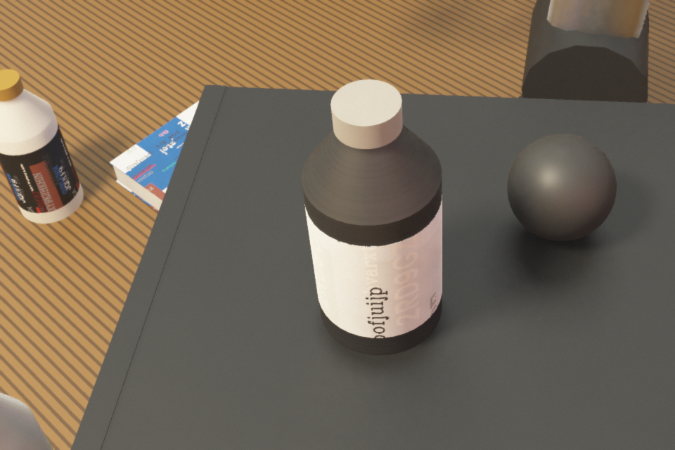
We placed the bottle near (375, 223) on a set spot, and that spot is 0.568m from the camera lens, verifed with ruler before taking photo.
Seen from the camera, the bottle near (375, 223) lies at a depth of 0.568m.
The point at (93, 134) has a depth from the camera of 1.422m.
